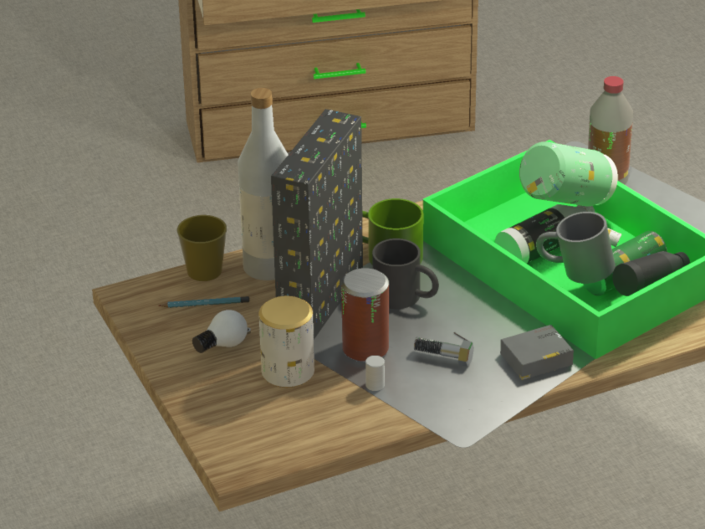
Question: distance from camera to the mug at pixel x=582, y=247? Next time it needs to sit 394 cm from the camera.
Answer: About 308 cm.

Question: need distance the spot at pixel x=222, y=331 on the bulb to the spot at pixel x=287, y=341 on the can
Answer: About 13 cm.

